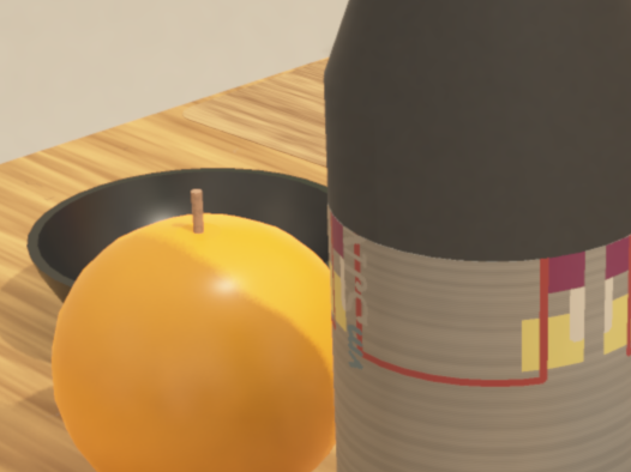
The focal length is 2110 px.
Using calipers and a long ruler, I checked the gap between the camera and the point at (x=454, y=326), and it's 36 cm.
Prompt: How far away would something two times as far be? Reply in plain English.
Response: It works out to 72 cm.

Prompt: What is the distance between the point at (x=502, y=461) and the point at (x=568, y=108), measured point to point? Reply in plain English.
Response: I get 6.5 cm.

